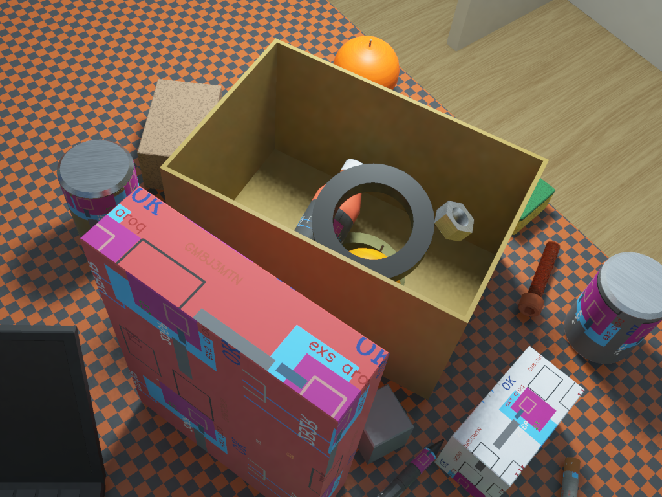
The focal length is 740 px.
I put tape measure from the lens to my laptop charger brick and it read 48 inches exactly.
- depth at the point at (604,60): 85.2 inches
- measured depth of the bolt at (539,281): 31.5 inches
